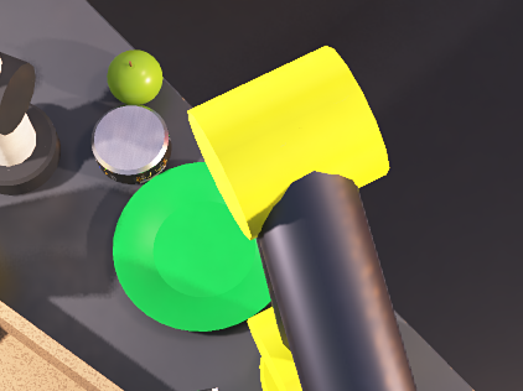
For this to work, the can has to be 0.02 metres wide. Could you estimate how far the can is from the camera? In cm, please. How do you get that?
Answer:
True size ≈ 8.3 cm
Edges: (94, 156), (167, 132)
Size in the image = √((167 − 94)² + (156 − 132)²) = 77 px
Focal length ≈ 1690 px
Distance = focal length × true size / size in the image = 1690 × 8.3 / 77 = 182.2 cm
